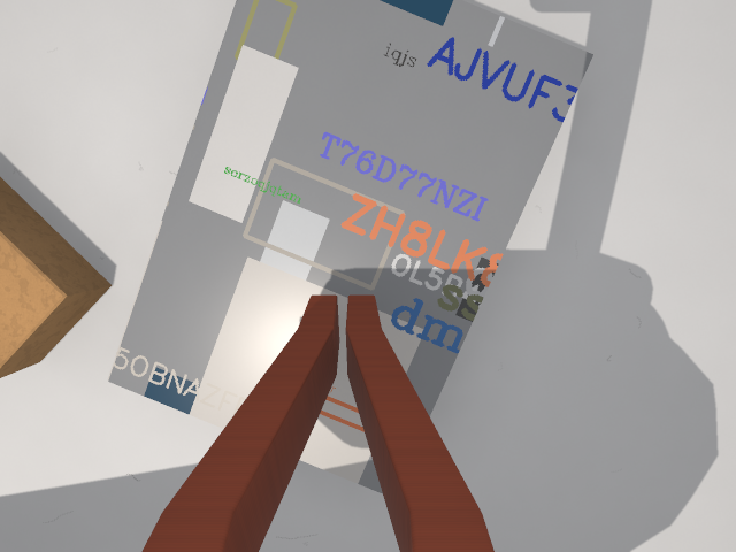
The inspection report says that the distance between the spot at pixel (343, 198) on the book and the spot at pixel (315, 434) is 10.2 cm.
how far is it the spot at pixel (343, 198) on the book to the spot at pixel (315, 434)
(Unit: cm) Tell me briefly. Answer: Straight line: 10.2 cm.
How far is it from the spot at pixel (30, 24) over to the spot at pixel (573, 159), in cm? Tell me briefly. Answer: I get 24.9 cm.
